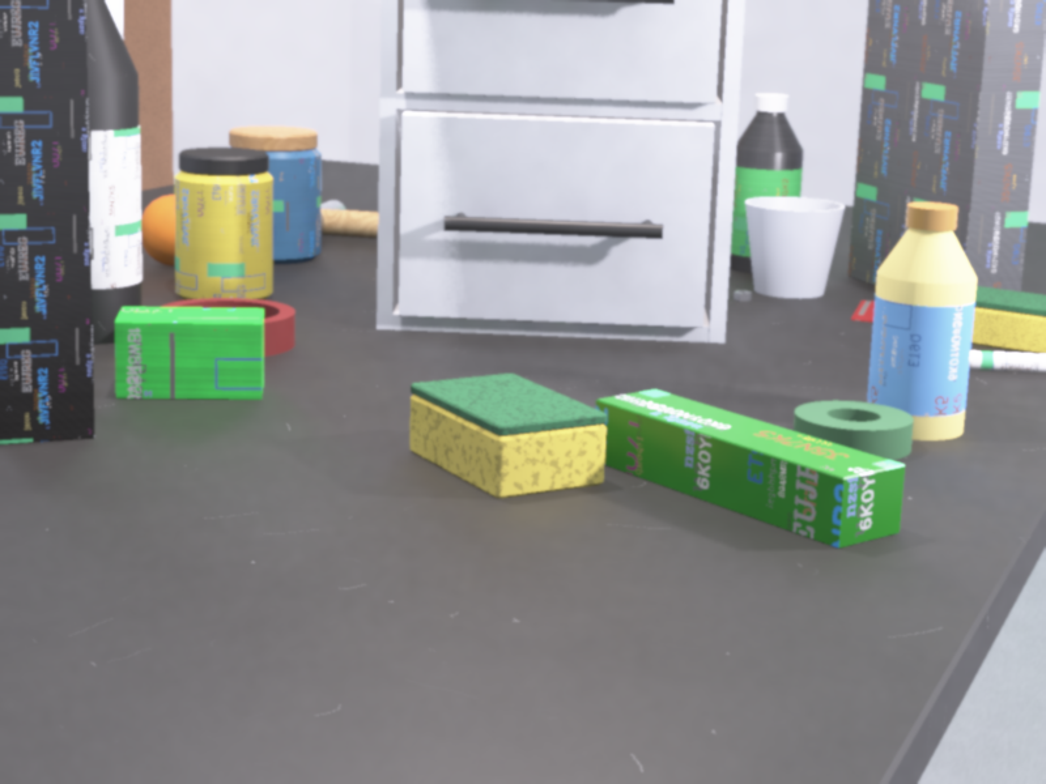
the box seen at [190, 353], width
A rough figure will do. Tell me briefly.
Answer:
Somewhere near 6 centimeters.
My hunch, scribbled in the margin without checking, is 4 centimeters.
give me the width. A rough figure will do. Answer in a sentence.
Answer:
I'd say 6 centimeters.
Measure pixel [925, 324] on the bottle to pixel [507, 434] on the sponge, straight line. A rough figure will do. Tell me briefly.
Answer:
About 29 centimeters, straight-line.
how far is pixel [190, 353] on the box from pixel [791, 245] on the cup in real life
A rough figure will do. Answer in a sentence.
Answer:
It's about 59 centimeters.
